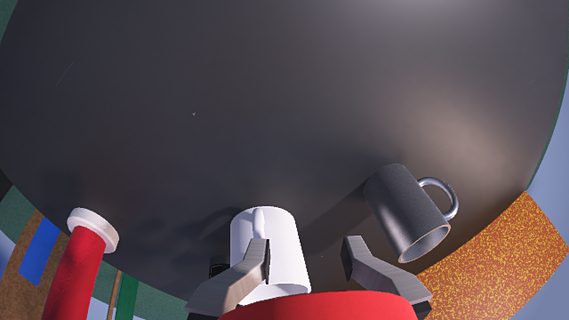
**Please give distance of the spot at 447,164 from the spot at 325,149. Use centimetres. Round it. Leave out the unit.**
21

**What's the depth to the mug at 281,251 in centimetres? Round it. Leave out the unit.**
20

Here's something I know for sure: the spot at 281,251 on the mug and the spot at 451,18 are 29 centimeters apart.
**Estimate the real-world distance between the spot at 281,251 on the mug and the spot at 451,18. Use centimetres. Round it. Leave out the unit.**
29

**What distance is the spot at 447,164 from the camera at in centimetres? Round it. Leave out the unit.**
26

